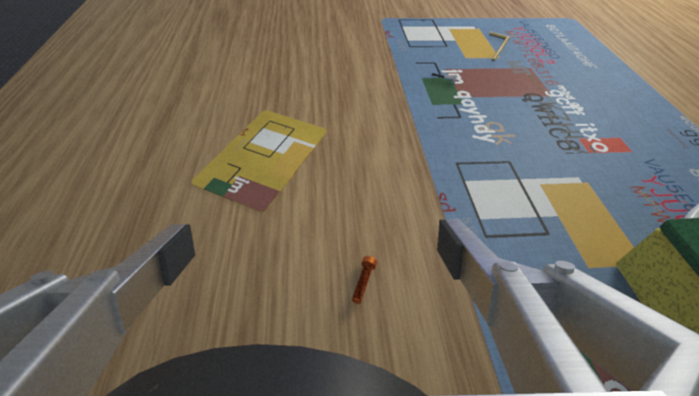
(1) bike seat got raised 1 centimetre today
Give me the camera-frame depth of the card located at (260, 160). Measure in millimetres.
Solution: The camera is separated from the card located at (260, 160) by 236 millimetres.
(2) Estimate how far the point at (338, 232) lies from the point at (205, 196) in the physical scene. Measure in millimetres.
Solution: A straight line from the point at (205, 196) to the point at (338, 232) would be 85 millimetres long.
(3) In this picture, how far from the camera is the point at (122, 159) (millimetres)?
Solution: Measured from the camera, the point at (122, 159) is 232 millimetres away.
